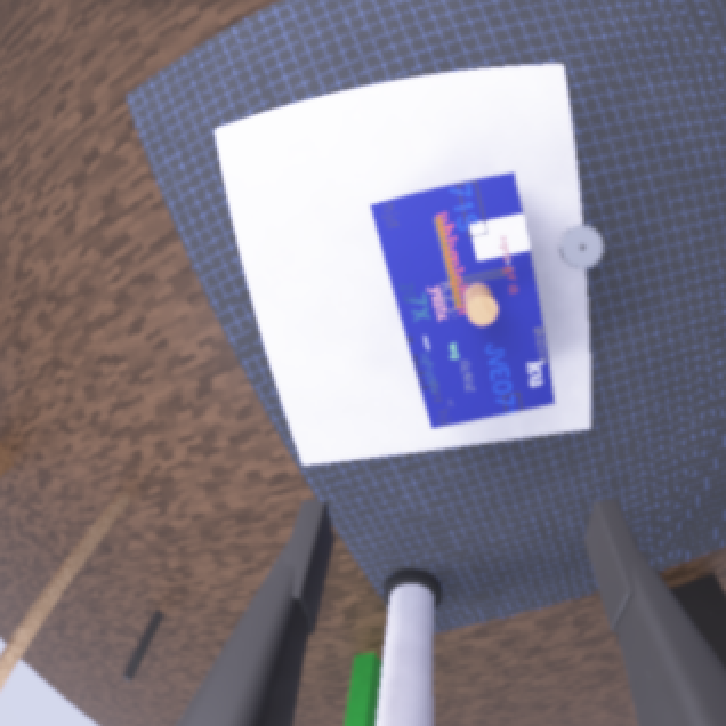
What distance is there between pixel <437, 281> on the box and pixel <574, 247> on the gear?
The vector from pixel <437, 281> on the box to pixel <574, 247> on the gear has a length of 6.7 inches.
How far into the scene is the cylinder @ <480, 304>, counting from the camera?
The camera is separated from the cylinder @ <480, 304> by 13.9 inches.
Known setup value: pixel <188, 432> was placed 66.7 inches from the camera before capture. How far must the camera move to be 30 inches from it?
That would be 36.7 inches.
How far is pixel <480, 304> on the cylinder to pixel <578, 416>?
The vector from pixel <480, 304> on the cylinder to pixel <578, 416> has a length of 11.1 inches.
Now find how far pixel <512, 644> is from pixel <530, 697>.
As the crow flies, pixel <530, 697> to pixel <512, 644> is 23.7 inches.
